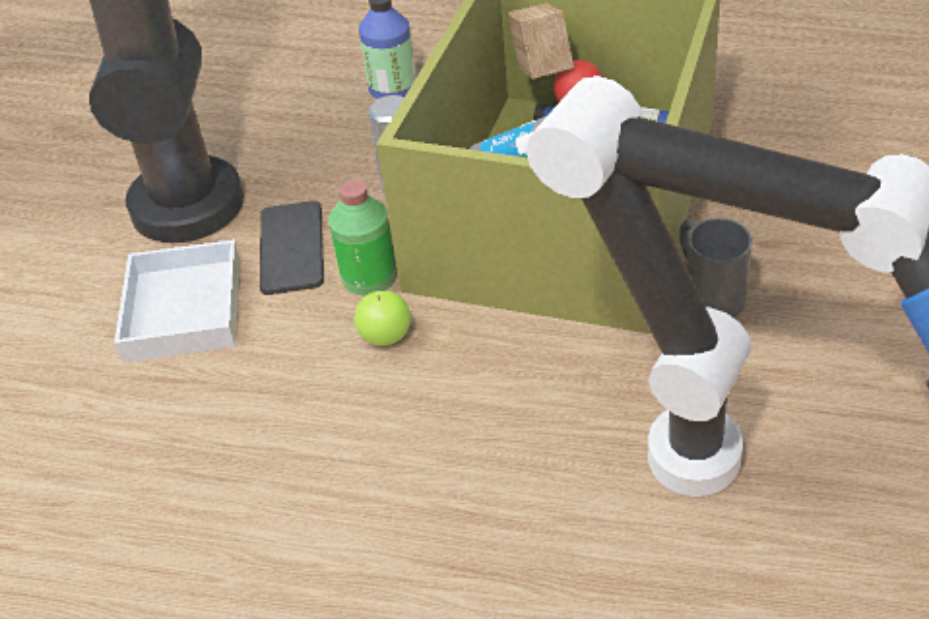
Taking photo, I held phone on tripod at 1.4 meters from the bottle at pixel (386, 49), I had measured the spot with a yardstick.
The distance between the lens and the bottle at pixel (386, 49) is 1.4 meters.
